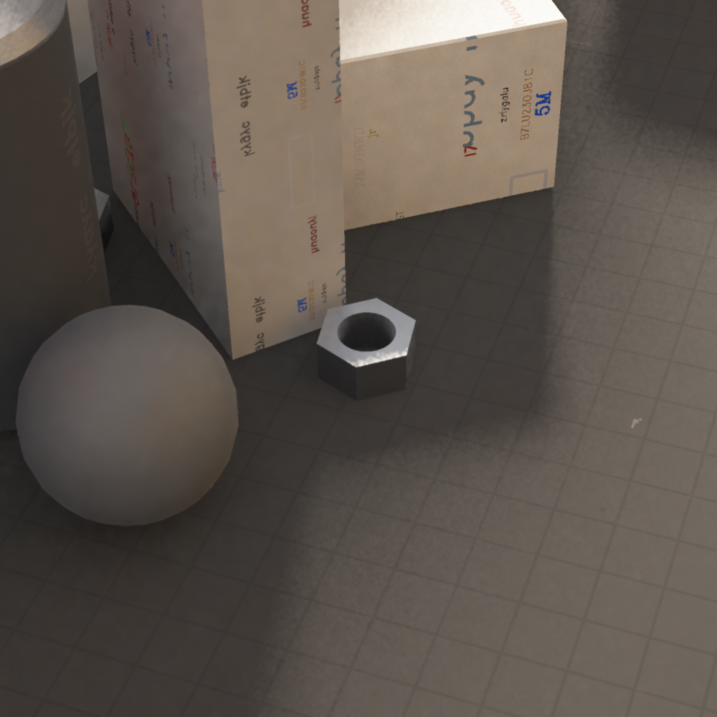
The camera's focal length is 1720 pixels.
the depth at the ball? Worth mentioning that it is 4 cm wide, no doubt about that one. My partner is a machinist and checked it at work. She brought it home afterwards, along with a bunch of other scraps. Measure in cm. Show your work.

Actual span ≈ 4.0 cm (from the question)
Edge pixels: (16, 415), (237, 415)
Span in pixels = 237 − 16 = 221 px
Depth = focal length × actual span ÷ span in pixels = 1720 × 4.0 ÷ 221 = 31.1 cm
